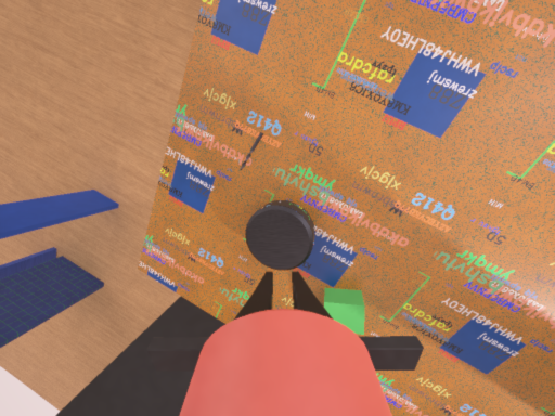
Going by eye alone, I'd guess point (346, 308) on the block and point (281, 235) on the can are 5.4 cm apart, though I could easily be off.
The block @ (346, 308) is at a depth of 25.2 cm.
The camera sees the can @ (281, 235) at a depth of 24.2 cm.
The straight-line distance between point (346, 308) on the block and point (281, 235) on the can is 12.1 cm.
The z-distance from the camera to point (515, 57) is 18 cm.
